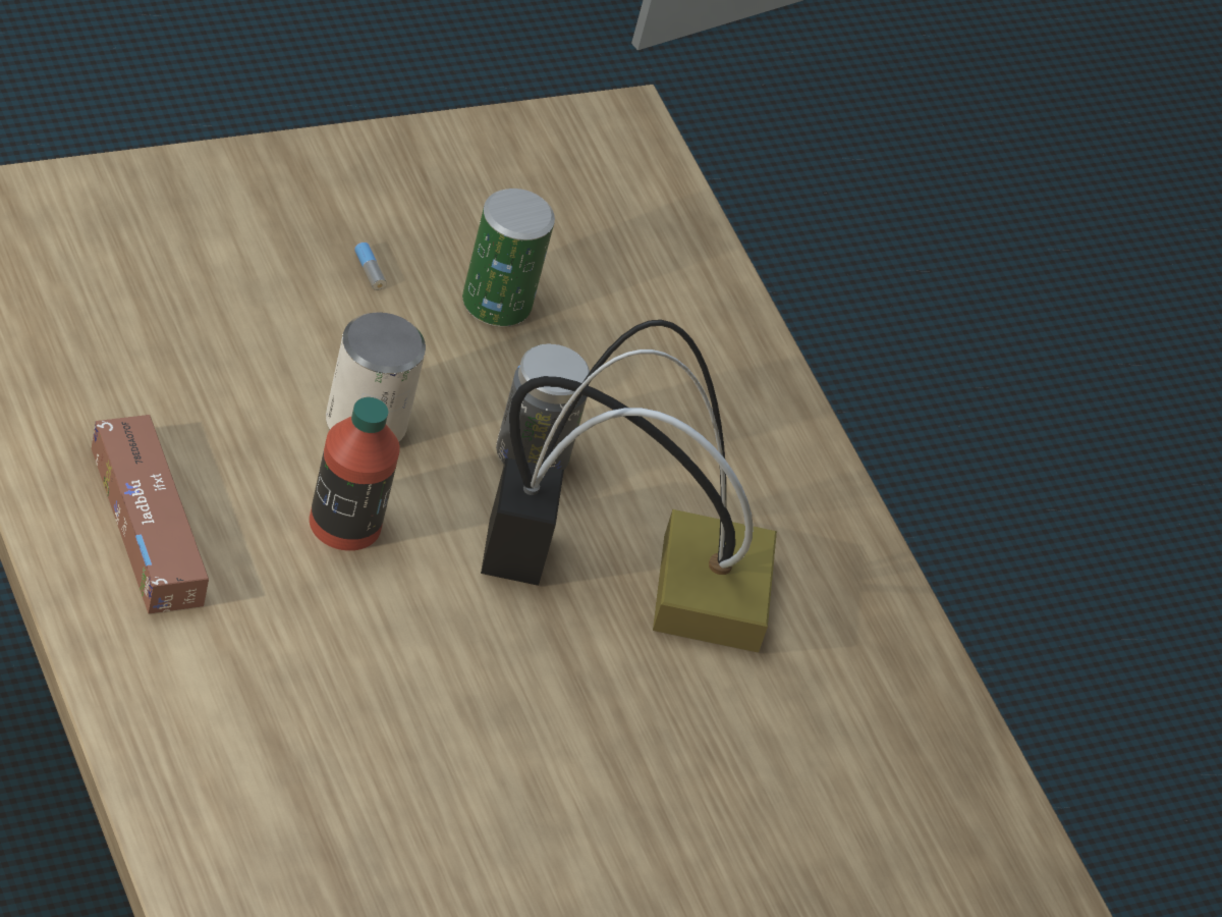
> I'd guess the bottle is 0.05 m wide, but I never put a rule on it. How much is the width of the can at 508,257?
0.06 m
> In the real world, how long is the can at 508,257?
0.13 m
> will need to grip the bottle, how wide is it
0.06 m
